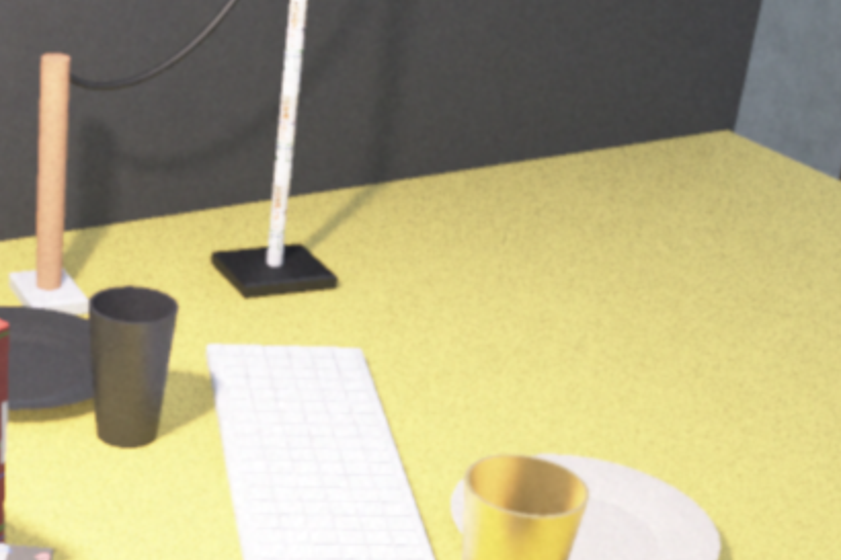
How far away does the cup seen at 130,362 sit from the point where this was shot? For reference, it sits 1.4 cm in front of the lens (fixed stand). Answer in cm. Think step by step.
1.4 cm can't be right, so I'll go by the picture.
True span: about 12.2 cm
Endpoints: (133, 286), (133, 448)
Apparent span = 448 - 286 = 162 px
Focal length: about 1830 px
Distance from the camera = focal length * true span / apparent span = 1830 * 12.2 / 162 = 137.8 cm
